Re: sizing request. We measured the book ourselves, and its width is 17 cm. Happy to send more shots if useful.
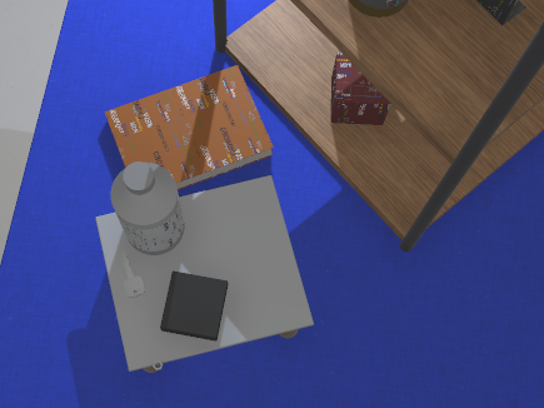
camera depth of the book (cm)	135.8
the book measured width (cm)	17
